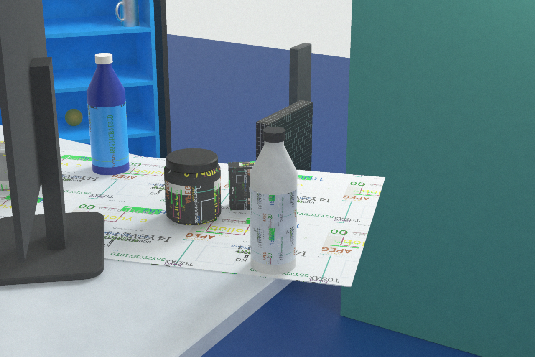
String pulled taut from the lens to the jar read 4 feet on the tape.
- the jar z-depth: 4 feet
